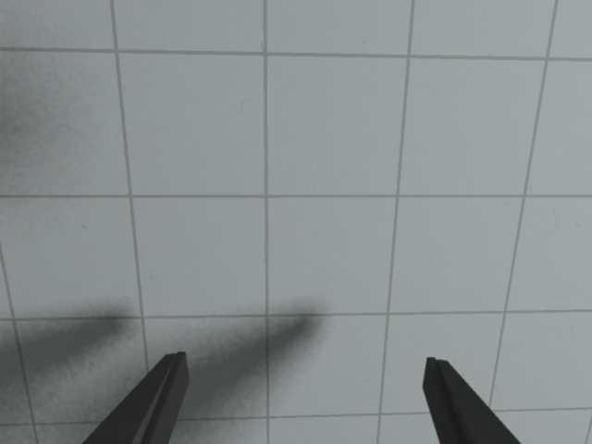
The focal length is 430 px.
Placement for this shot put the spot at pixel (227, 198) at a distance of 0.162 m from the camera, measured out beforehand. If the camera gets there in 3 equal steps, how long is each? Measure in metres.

0.054

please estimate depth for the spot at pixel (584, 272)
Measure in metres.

0.179

